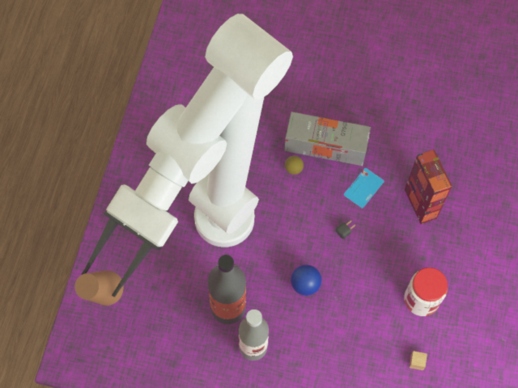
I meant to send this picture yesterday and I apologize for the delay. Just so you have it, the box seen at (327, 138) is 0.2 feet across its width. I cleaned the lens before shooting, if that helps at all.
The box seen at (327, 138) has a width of 0.2 feet.
